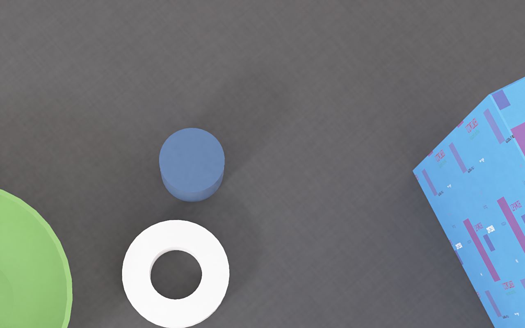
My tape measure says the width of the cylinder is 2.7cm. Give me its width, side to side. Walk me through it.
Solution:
True span = 2.7 cm (your figure)
There's nothing to calculate: the width is 2.7 cm.
